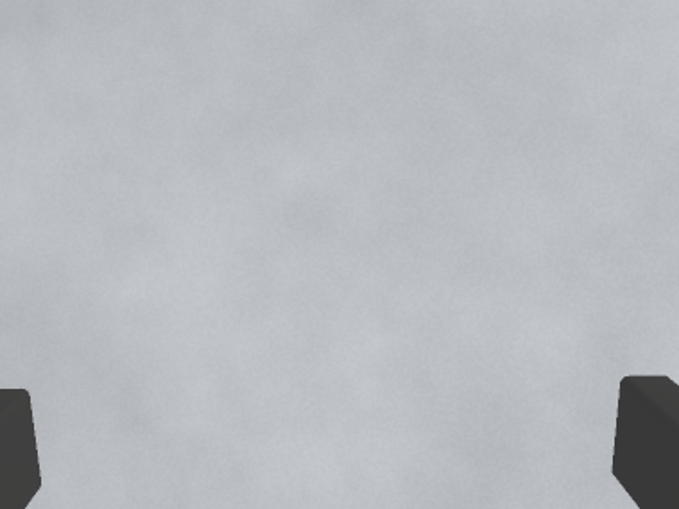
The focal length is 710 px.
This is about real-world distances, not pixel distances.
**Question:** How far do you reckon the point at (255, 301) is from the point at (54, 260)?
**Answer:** about 6 centimetres

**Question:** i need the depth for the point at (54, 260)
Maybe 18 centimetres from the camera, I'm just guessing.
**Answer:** about 19 centimetres

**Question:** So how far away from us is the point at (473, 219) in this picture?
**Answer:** about 18 centimetres

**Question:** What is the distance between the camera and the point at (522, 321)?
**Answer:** about 17 centimetres

